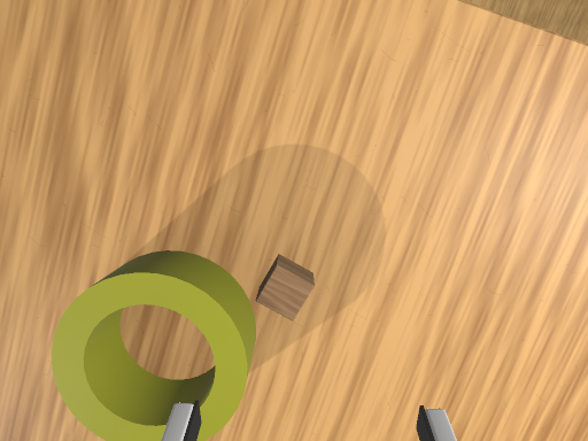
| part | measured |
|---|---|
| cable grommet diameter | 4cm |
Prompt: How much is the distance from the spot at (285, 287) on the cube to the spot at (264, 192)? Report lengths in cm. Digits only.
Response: 6.3

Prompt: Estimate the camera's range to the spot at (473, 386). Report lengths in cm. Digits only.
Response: 28.3

